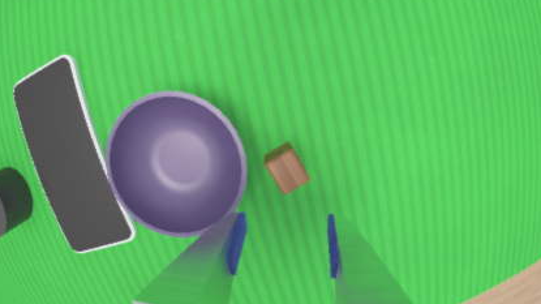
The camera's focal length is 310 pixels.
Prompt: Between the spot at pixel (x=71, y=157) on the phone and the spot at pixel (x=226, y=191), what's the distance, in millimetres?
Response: 121

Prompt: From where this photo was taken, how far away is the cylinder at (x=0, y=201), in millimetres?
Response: 177

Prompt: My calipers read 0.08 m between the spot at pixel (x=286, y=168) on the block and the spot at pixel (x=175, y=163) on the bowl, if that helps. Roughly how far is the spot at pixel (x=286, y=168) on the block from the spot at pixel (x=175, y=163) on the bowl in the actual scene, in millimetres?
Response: 80

